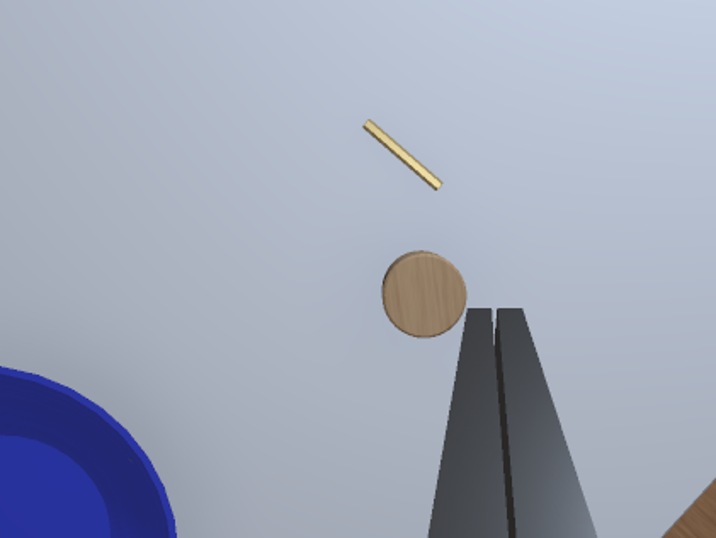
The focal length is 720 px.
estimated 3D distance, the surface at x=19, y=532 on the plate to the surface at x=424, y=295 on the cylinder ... 0.205 meters
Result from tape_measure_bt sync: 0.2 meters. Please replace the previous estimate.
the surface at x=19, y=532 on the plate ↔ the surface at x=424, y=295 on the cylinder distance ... 0.2 meters
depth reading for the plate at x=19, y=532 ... 0.321 meters
